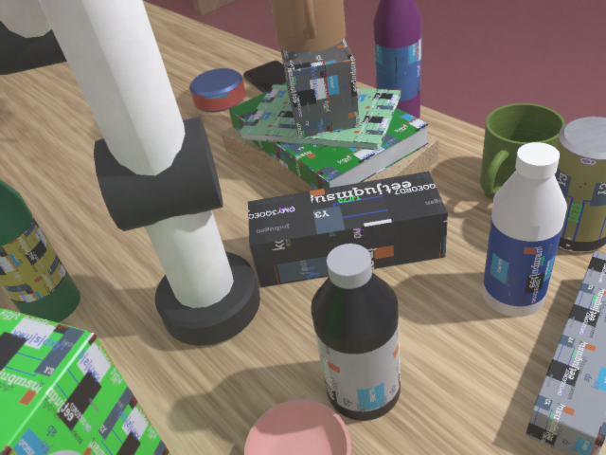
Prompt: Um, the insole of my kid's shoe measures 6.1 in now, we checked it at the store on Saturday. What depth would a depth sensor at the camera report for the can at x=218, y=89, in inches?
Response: About 33 in from the camera.

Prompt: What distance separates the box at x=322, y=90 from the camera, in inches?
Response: About 24 in.

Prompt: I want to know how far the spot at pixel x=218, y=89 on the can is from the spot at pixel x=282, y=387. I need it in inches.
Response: About 20 in apart.

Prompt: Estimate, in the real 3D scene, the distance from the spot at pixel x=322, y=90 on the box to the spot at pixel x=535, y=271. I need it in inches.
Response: It comes to 12 in.

